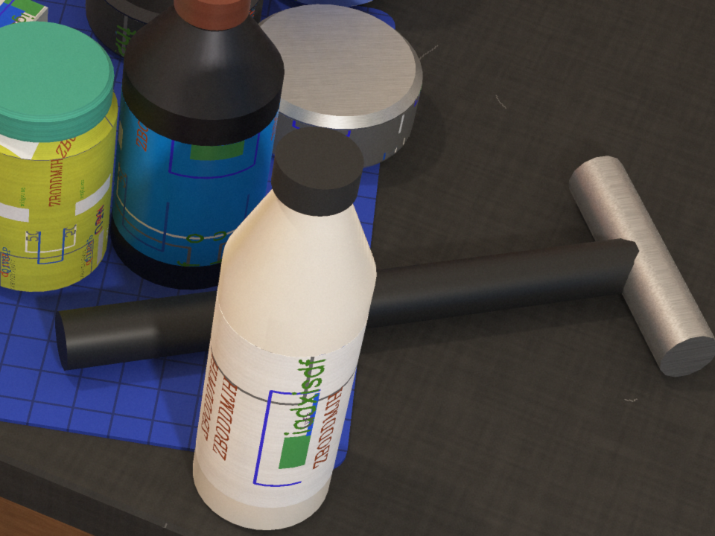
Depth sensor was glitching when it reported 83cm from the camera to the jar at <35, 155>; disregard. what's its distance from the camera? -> 78.3cm
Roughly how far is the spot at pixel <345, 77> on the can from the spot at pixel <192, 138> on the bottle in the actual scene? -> 14cm
